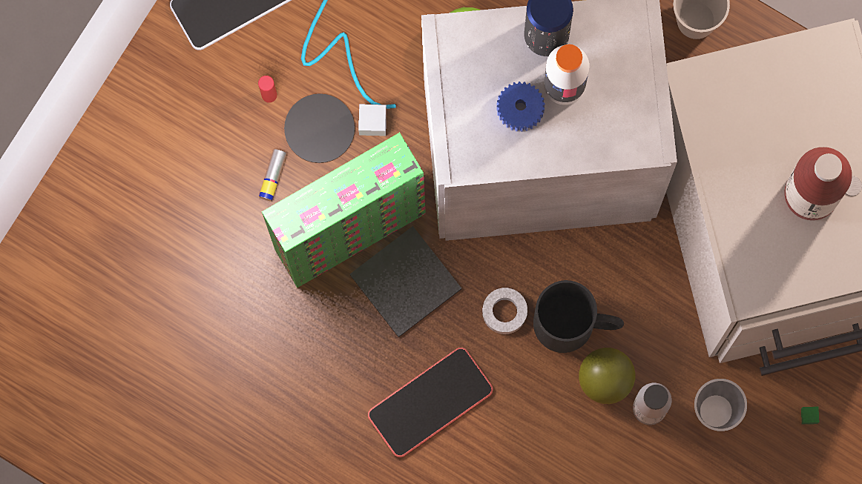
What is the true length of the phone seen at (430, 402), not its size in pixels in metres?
Around 0.15 m long.
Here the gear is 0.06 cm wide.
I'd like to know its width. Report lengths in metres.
0.06 cm can't be right. It looks like about 0.06 m.
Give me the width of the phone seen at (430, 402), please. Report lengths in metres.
I'd estimate 0.07 m.
